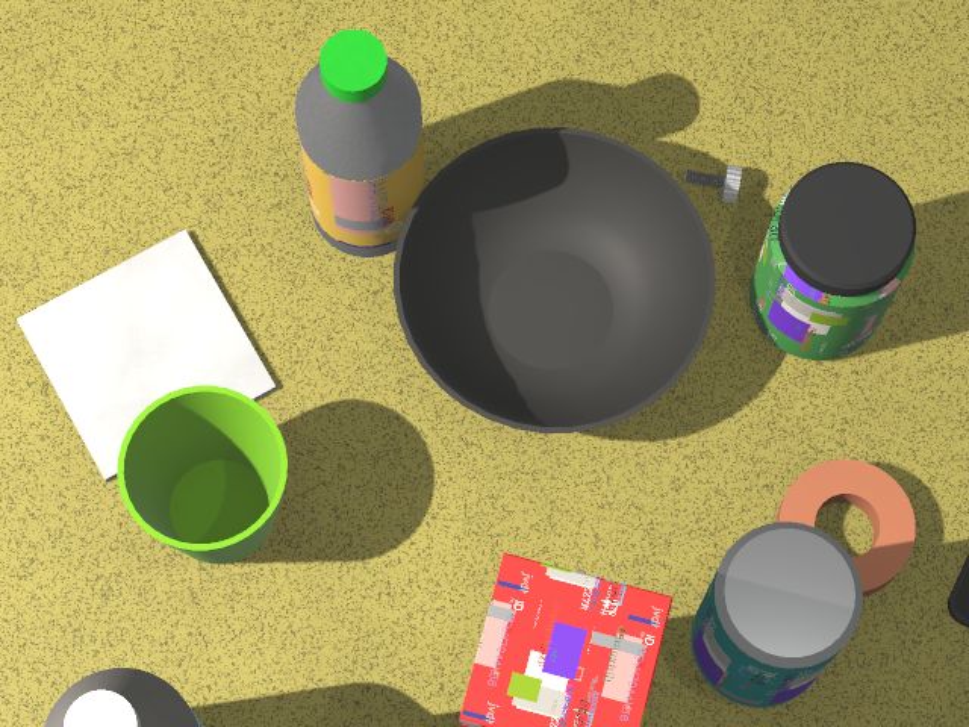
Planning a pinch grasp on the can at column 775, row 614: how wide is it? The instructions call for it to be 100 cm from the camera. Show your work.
Distance from the camera ≈ 107.3 cm
Edge pixels: (712, 583), (841, 647)
Span in pixels = sqrt((841 - 712)^2 + (647 - 583)^2) = 144 px
Focal length ≈ 2430 px
Real span = distance from the camera * span in pixels / focal length = 107.3 * 144 / 2430 = 6.4 cm
